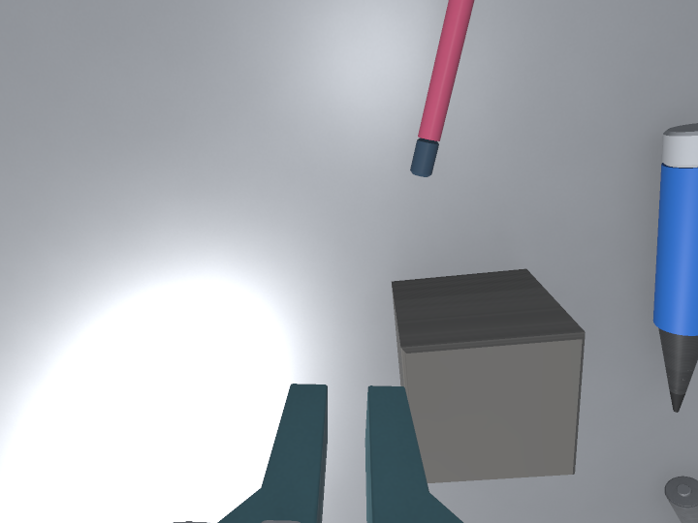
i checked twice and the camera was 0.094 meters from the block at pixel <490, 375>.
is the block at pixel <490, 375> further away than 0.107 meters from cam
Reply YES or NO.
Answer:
NO
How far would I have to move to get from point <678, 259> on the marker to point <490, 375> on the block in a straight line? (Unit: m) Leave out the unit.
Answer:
0.06
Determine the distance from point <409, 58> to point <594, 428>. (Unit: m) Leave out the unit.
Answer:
0.124
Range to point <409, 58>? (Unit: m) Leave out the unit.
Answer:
0.107
